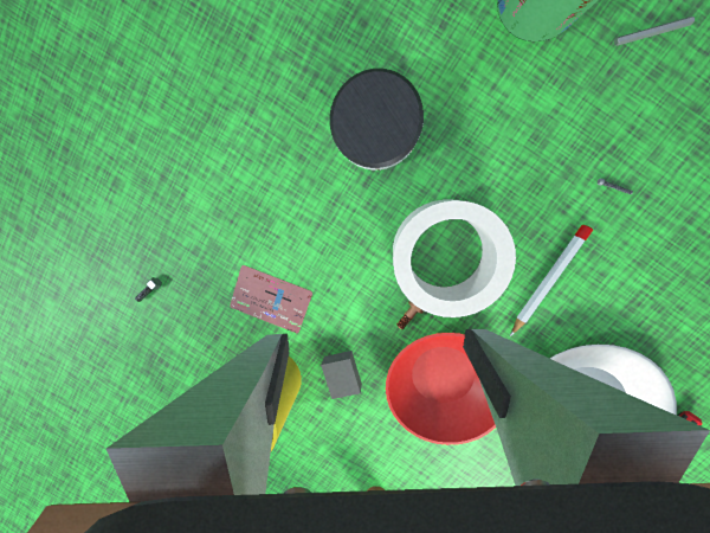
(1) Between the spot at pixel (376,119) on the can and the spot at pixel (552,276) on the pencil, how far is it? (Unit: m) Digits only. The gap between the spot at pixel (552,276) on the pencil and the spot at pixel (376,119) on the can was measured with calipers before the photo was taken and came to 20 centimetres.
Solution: 0.2
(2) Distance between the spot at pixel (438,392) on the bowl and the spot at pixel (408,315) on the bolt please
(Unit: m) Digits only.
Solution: 0.088
